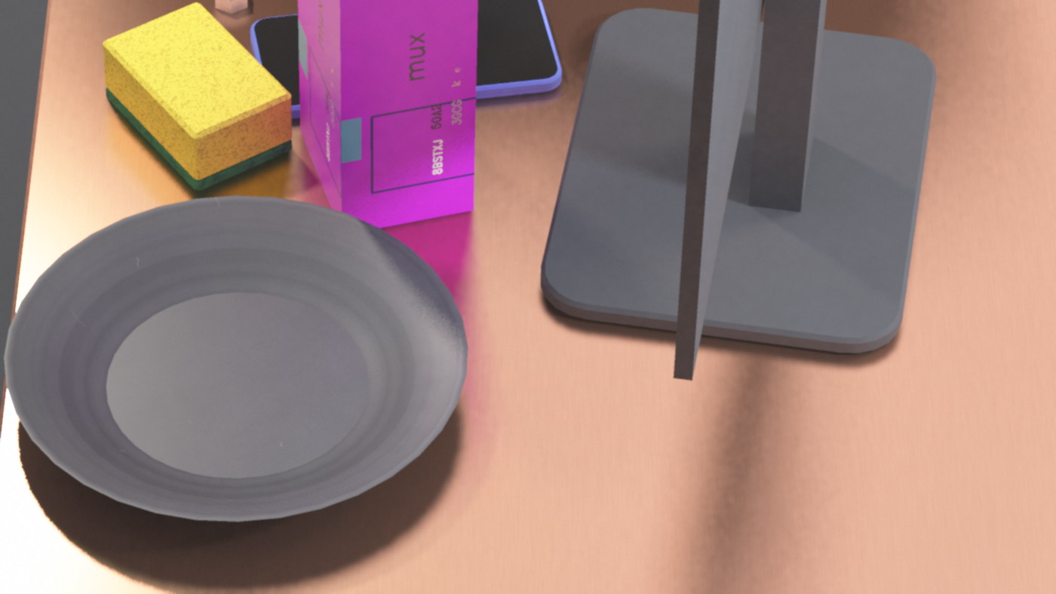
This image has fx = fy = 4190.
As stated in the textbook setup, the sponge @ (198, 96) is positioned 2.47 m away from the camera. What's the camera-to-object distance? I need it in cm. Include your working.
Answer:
Depth ≈ 247.0 cm, as given
There's nothing to calculate: the depth is 247.0 cm.
